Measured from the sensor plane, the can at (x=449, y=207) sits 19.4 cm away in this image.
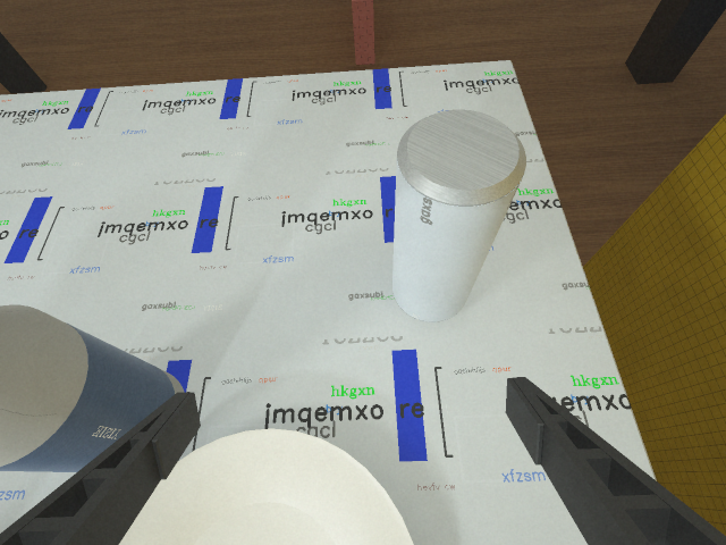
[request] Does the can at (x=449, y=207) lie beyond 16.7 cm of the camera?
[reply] Yes.
